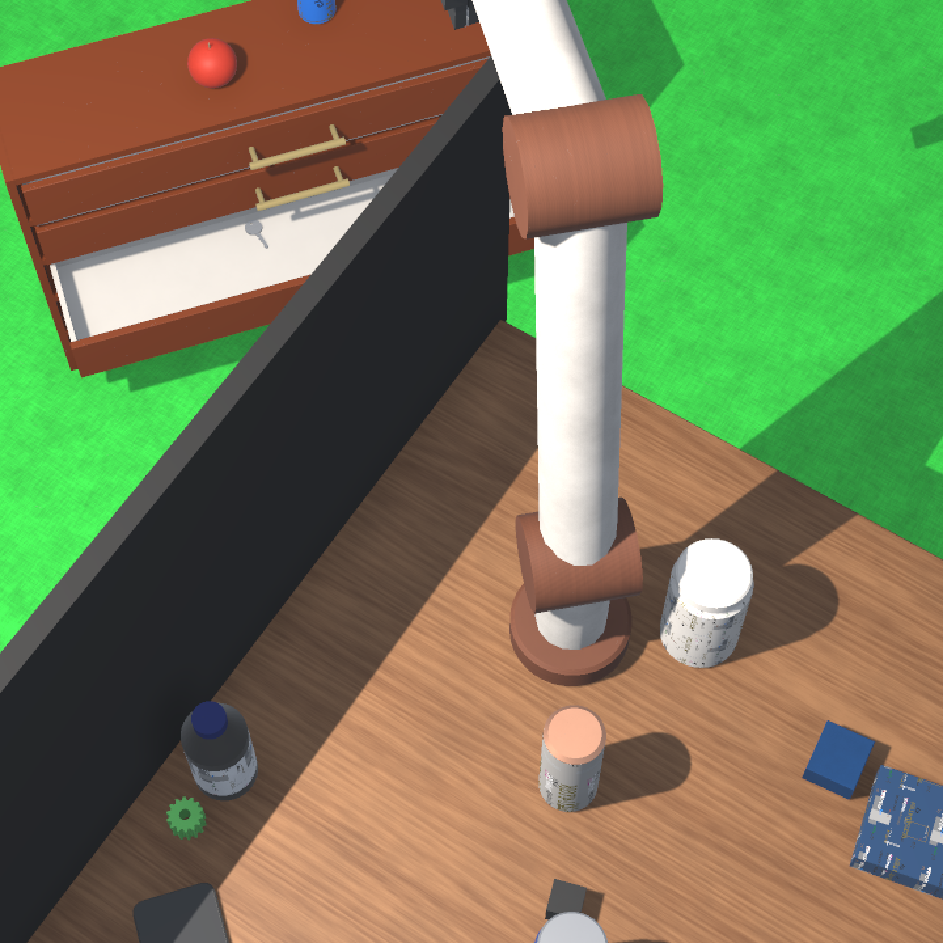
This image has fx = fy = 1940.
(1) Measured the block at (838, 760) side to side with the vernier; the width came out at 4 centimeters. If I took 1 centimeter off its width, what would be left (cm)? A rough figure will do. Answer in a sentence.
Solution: That comes to 3 centimeters.
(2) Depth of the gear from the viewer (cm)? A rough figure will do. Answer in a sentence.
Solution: It's 158 centimeters away.
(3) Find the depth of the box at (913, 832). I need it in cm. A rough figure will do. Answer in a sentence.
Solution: The depth is 154 centimeters.
